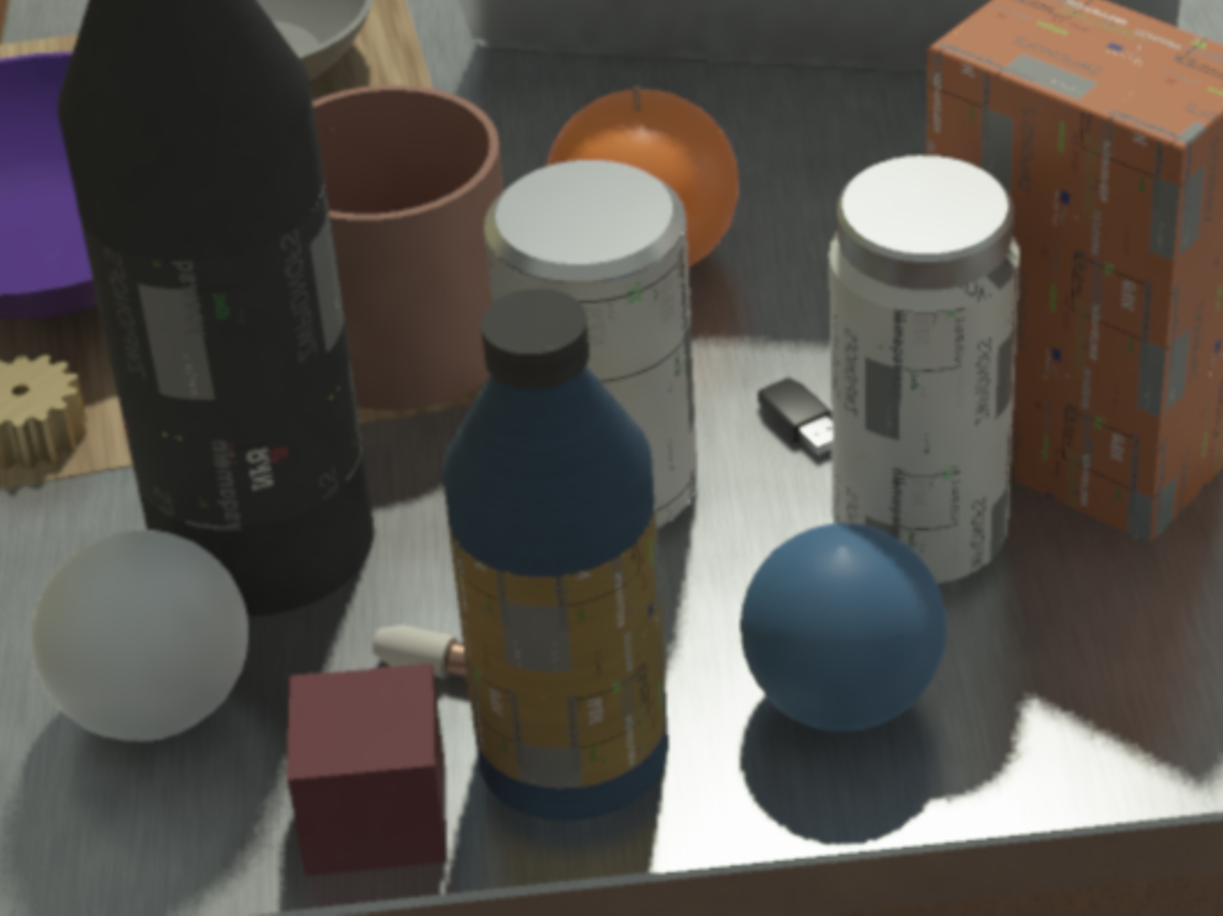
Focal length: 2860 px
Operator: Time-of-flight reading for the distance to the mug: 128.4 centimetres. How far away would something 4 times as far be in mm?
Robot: 5136 millimetres.
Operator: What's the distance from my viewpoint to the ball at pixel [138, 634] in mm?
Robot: About 1119 millimetres.
